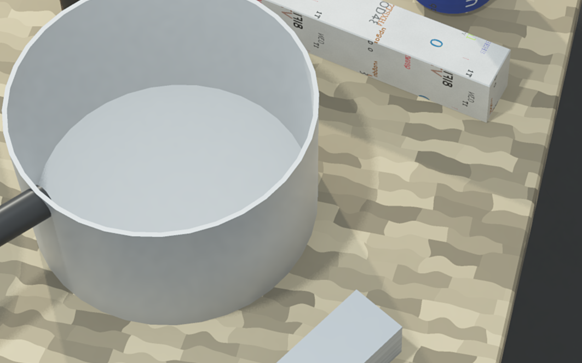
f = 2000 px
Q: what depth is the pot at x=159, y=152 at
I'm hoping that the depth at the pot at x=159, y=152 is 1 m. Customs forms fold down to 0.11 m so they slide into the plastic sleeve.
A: Approx. 1.37 m
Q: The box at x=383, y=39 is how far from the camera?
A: Approx. 1.37 m
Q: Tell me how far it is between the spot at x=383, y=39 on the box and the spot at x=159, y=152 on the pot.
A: Approx. 0.17 m
